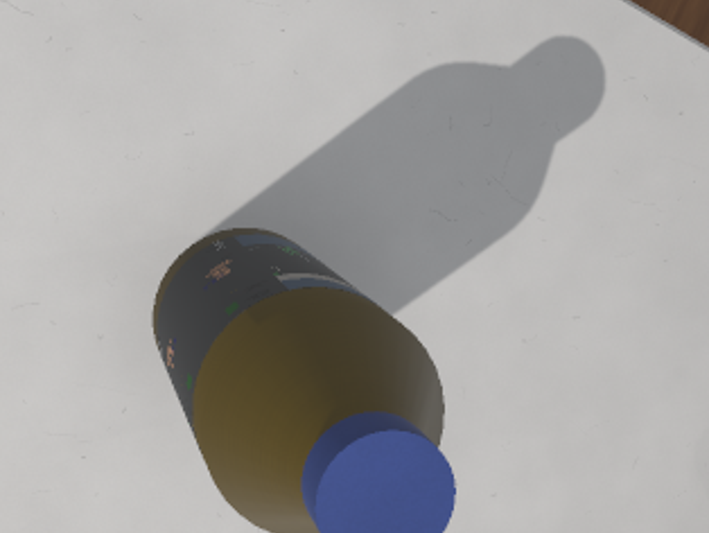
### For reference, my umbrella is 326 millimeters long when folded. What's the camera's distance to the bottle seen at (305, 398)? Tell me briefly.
Looks like 263 millimeters.

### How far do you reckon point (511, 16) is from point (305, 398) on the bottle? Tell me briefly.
approx 199 millimeters

